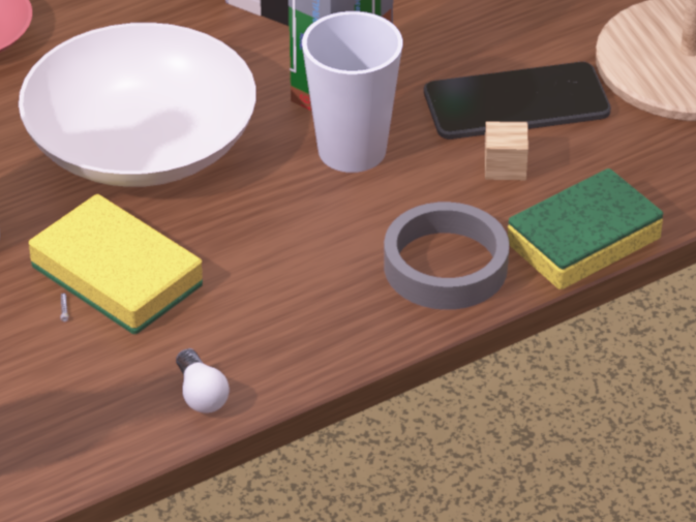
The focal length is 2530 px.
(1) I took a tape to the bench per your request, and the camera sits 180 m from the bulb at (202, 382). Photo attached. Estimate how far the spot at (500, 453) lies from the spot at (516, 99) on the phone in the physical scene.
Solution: ~86 cm
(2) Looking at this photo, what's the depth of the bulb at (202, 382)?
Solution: About 180 cm, going by the photo. Is 180 m a typo?
